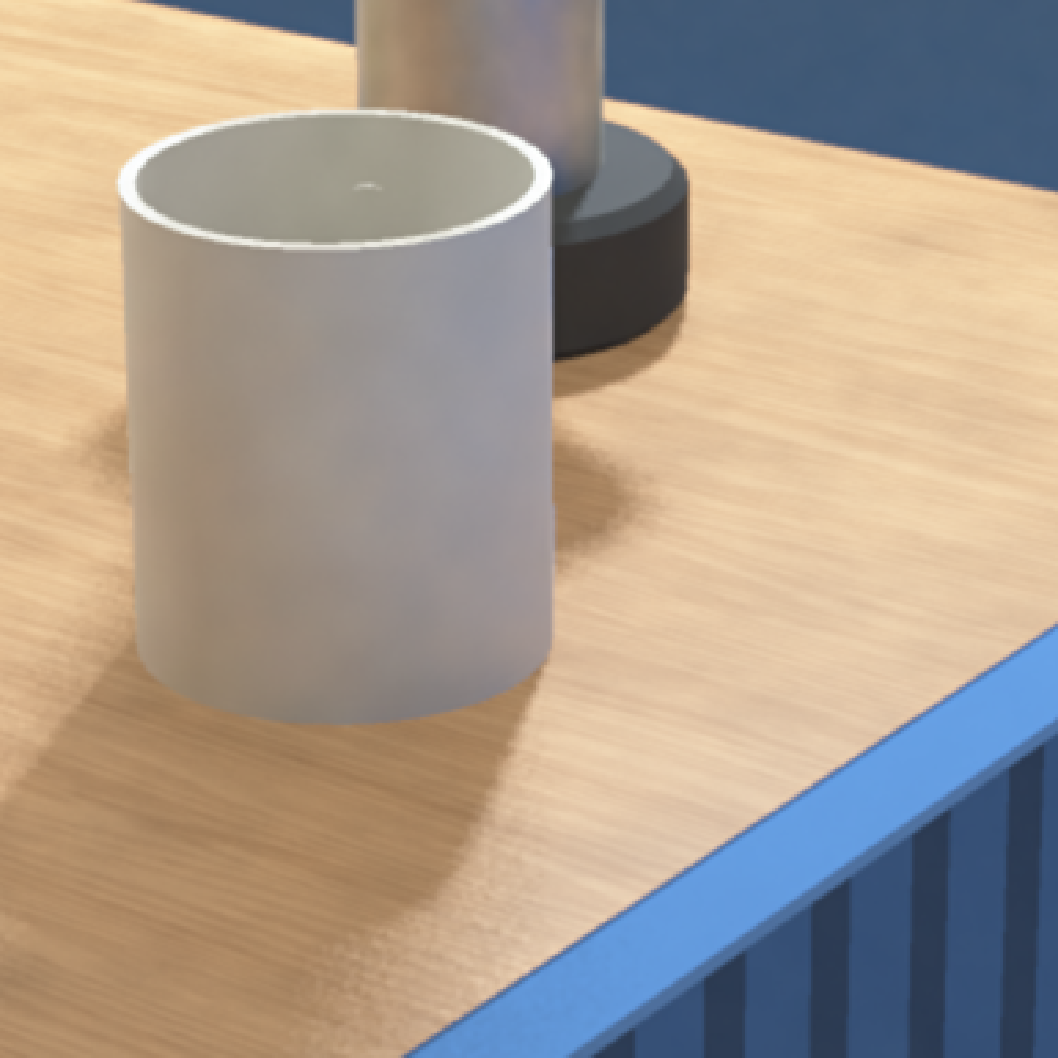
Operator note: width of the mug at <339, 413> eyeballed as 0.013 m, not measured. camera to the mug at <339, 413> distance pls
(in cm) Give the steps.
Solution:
True size ≈ 8.5 cm
Endpoints: (127, 417), (550, 417)
Apparent size = 550 - 127 = 423 px
Focal length ≈ 4920 px
Depth = focal length * true size / apparent size = 4920 * 8.5 / 423 = 98.9 cm
